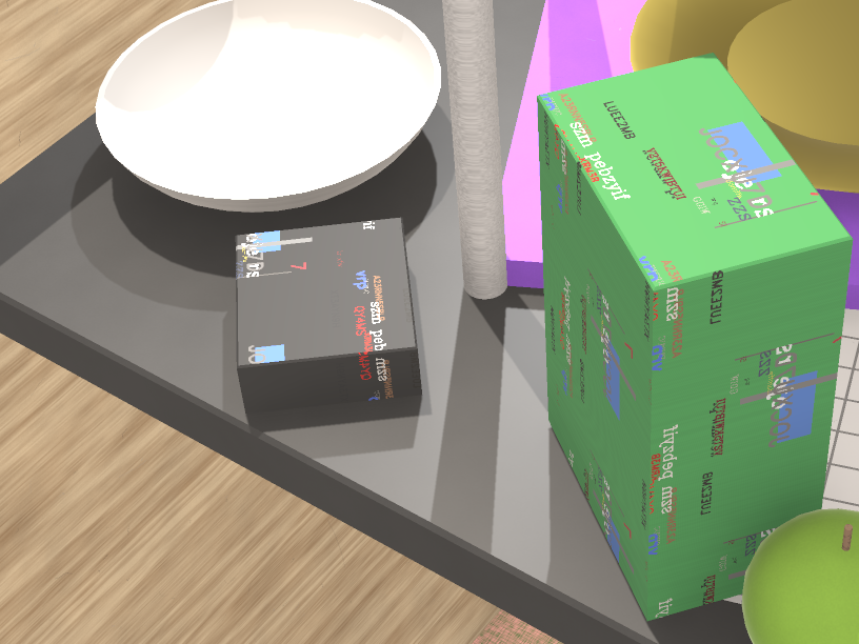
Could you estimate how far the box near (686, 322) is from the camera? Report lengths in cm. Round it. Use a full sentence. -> The box near (686, 322) is at a depth of 53 cm.
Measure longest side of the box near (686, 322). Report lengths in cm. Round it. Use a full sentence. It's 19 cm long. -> The overall length of the box near (686, 322) works out to 19 cm.
